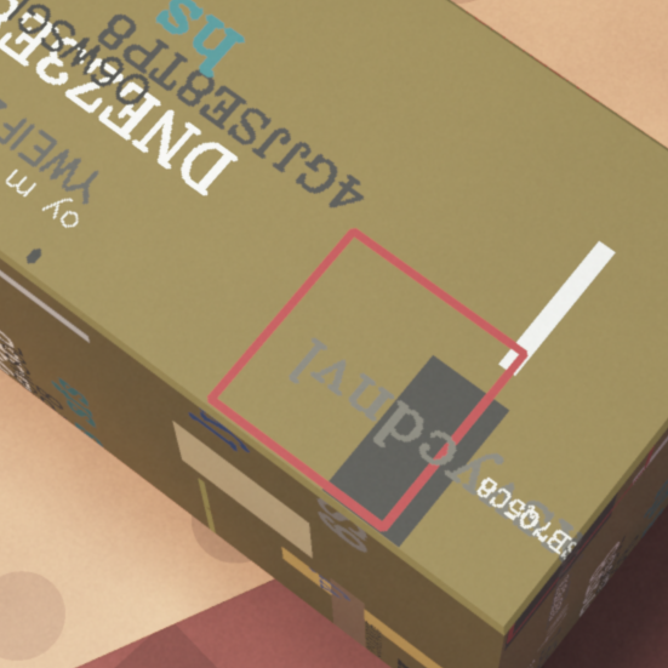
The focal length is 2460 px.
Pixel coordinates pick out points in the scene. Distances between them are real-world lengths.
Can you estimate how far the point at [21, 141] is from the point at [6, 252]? 0.7 inches.
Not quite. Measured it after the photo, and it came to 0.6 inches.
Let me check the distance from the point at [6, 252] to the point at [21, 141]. 0.6 inches.
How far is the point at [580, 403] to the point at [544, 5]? 4.1 inches.
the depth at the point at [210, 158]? 12.1 inches.
